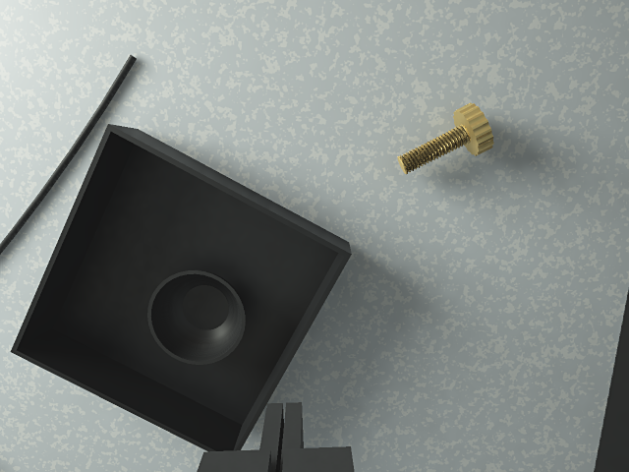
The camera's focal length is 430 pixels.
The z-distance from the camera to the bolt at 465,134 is 32.1 centimeters.
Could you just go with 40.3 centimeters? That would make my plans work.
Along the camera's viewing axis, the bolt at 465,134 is 32.1 centimeters out.
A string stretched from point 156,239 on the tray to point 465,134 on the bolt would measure 26.6 centimeters.
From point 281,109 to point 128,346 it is 25 centimeters.
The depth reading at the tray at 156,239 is 36.8 centimeters.
